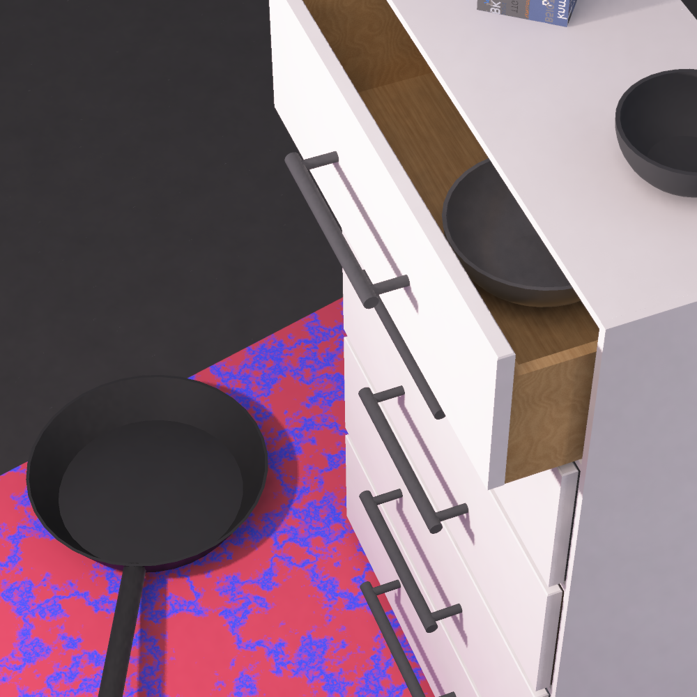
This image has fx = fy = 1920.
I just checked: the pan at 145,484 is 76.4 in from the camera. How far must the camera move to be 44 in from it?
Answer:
32.4 in
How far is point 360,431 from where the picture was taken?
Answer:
68.8 in
